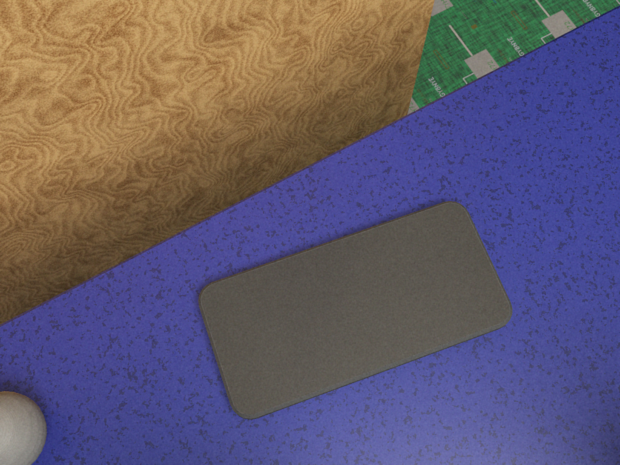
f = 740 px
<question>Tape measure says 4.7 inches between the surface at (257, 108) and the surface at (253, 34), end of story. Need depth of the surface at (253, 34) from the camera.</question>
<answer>~24.3 inches</answer>
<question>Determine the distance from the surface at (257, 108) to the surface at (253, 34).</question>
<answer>4.7 inches</answer>
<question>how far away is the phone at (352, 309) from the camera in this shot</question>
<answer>~15.2 inches</answer>
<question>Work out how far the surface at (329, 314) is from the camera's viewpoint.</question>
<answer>~15.1 inches</answer>
